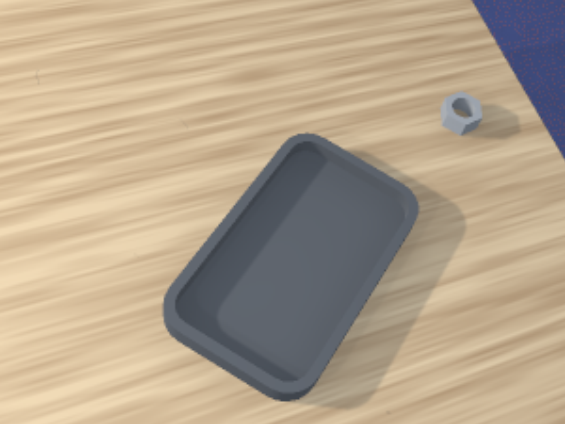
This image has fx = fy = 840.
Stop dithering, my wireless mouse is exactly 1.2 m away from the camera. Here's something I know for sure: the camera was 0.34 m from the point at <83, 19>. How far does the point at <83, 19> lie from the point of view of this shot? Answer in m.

0.34 m

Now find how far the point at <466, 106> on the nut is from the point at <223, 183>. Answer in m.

0.106 m

